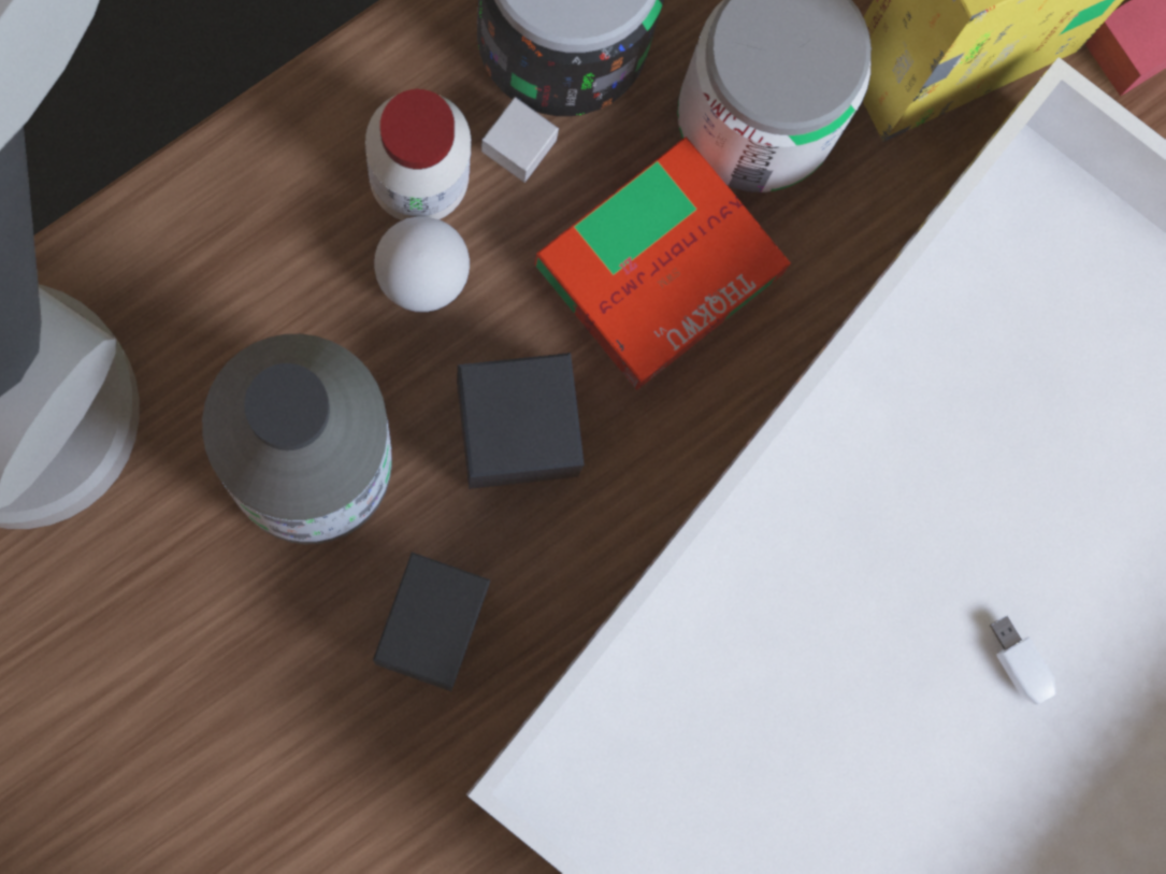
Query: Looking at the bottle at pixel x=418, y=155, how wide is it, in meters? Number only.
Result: 0.041
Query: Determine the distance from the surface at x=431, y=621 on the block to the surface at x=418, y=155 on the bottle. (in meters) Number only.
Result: 0.187
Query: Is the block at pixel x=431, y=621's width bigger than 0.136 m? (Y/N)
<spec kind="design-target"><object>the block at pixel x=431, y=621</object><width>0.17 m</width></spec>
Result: N
